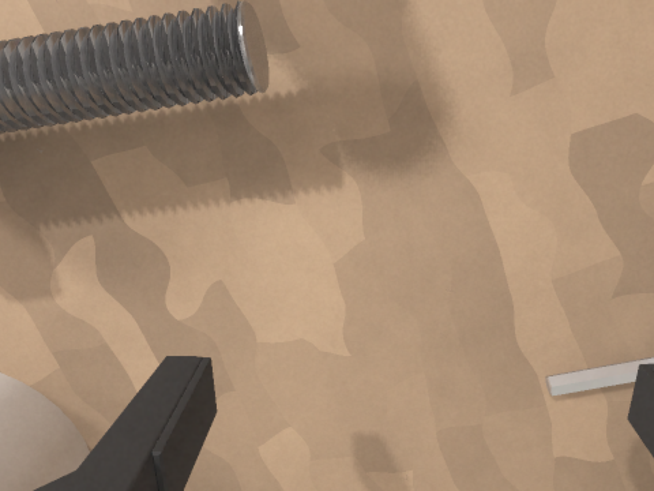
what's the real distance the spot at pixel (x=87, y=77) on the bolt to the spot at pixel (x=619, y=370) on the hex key 16.5 centimetres
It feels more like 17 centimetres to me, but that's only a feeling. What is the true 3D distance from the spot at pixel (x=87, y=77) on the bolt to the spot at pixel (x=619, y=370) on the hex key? 16.5 centimetres
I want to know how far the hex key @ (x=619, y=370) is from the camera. 15.8 centimetres
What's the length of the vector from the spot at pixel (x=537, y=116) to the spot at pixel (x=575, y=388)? 8.4 centimetres
